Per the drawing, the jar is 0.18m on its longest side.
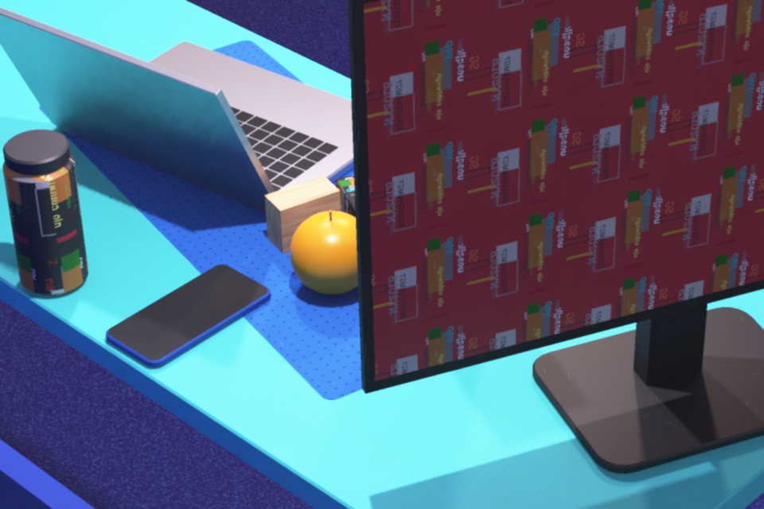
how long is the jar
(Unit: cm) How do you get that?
True size = 18.0 cm (as stated)
Answer: 18.0 cm
